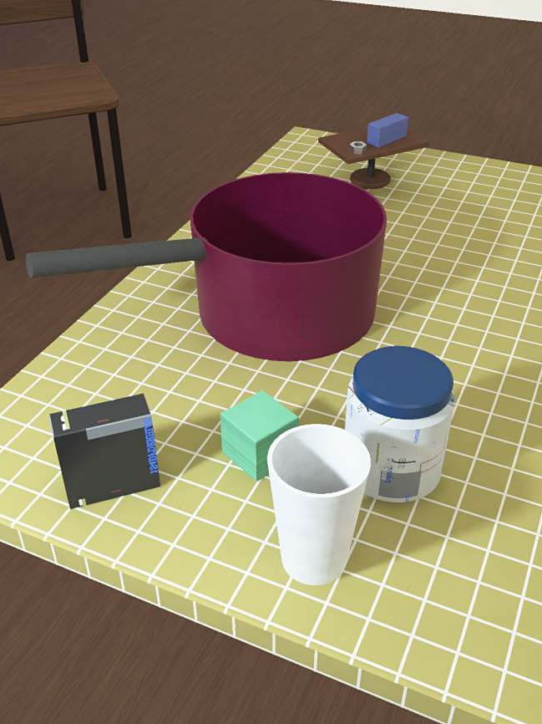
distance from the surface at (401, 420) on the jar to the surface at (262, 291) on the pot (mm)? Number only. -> 218
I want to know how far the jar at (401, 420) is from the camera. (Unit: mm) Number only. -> 599
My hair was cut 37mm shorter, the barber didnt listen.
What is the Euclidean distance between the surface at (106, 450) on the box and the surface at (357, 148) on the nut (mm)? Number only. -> 606
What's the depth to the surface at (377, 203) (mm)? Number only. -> 831
